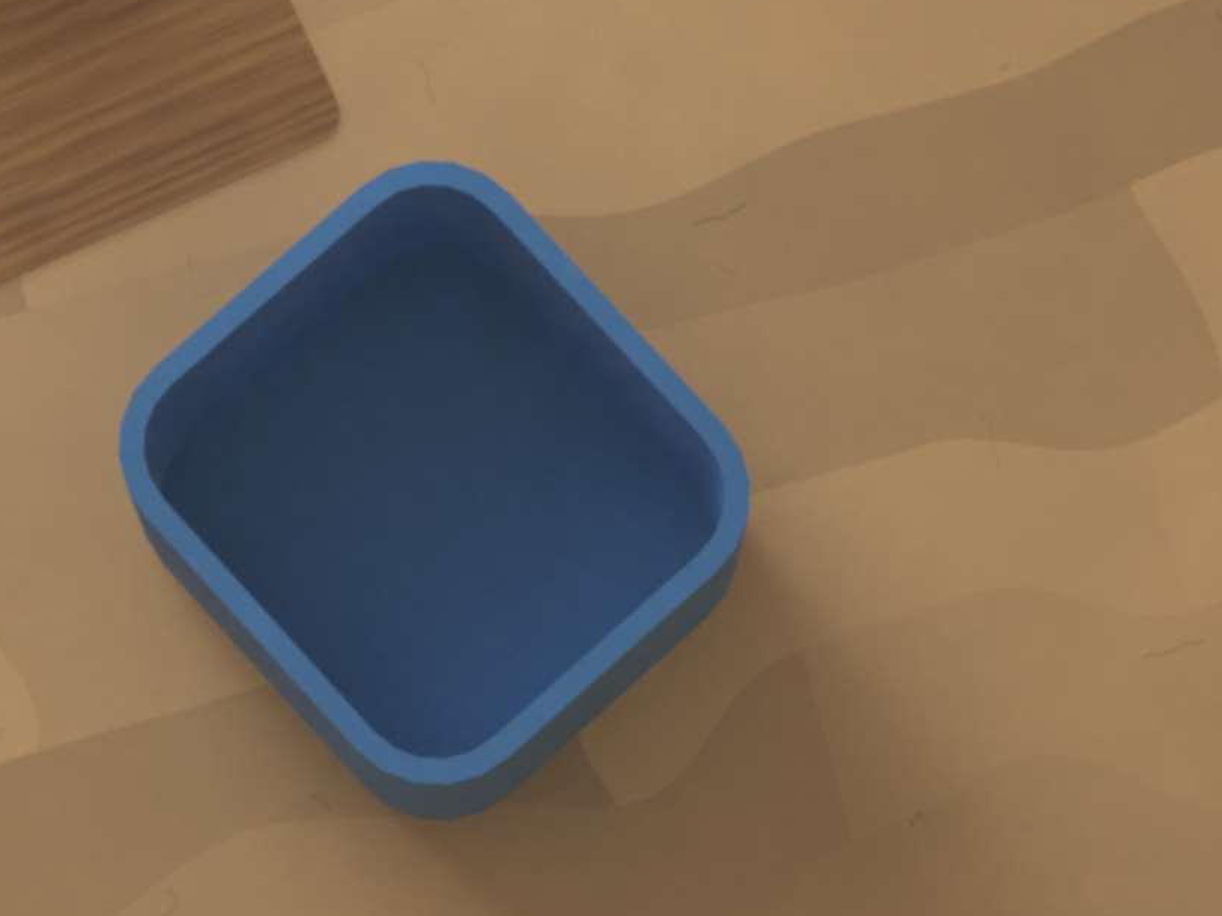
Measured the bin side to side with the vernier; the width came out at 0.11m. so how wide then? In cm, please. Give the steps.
True span ~ 11.0 cm (as stated)
There's nothing to calculate: the width is 11.0 cm.
